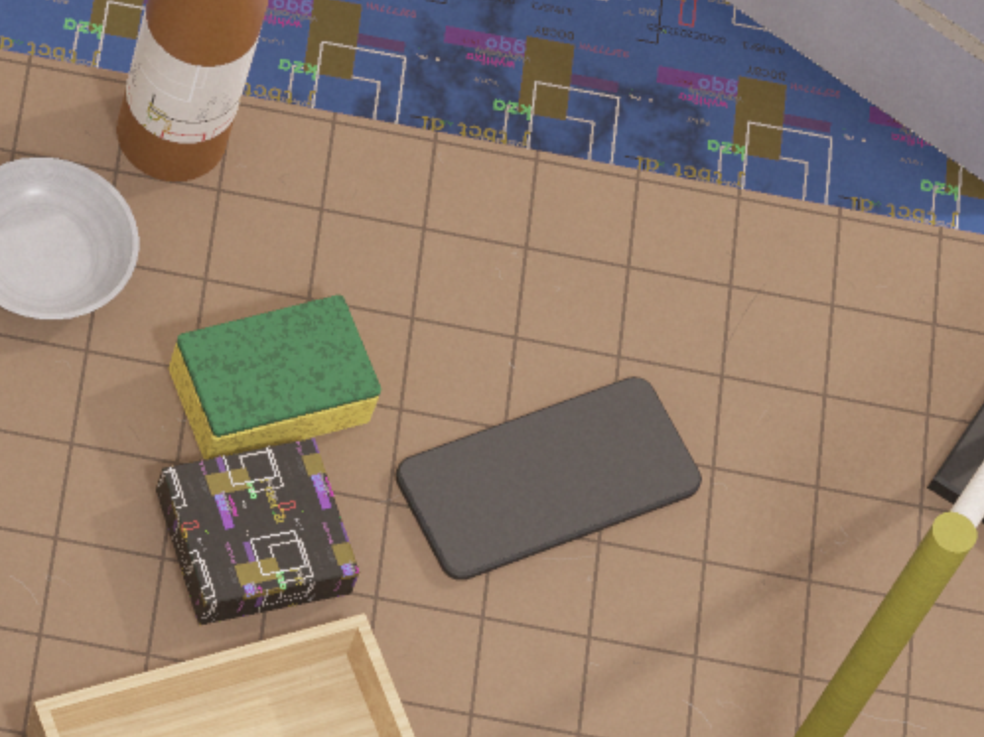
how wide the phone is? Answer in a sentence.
That'd be about 0.07 m.
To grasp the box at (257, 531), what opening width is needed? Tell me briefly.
The box at (257, 531): about 0.09 m.
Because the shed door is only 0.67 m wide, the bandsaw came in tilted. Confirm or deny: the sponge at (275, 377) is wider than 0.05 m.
yes
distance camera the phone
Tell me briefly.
2.4 m or so.
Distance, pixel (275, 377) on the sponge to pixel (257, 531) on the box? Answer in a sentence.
They're about 0.09 m apart.
